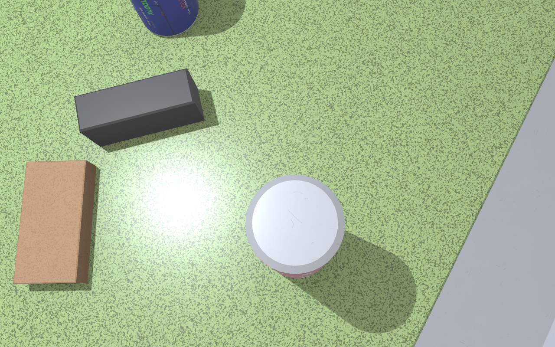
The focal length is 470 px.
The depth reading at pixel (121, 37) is 429 millimetres.
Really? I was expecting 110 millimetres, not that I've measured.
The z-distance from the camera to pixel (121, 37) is 429 millimetres.
